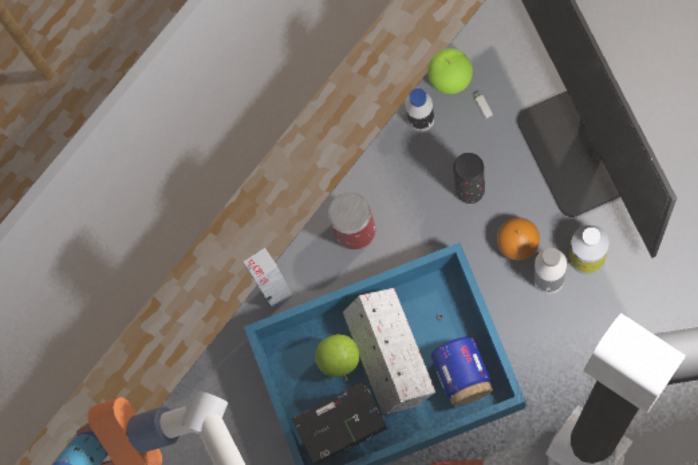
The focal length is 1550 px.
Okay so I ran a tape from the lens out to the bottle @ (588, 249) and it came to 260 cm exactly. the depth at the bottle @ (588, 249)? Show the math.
Depth ≈ 260.0 cm (your figure)
No estimate is needed, so the answer is 260.0 cm.
